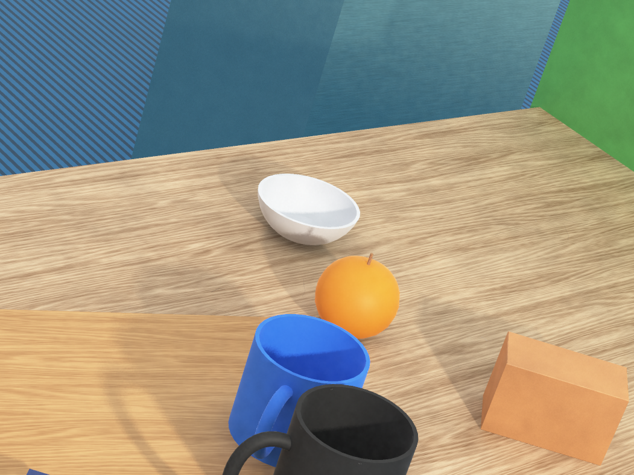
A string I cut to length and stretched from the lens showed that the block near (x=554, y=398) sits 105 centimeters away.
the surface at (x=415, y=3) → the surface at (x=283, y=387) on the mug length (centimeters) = 117
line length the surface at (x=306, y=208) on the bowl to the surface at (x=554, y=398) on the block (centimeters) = 27
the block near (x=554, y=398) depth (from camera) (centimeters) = 105
